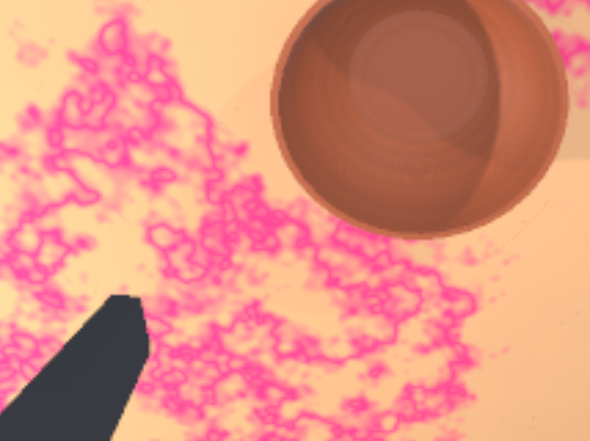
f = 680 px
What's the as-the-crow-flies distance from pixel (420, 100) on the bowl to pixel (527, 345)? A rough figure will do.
0.15 meters or so.
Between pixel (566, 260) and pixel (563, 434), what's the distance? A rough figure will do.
Roughly 0.11 meters in a straight line.
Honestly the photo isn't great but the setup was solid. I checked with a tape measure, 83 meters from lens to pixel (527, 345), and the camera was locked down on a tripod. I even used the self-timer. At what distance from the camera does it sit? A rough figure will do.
83 meters can't be right. It looks like about 0.35 meters.
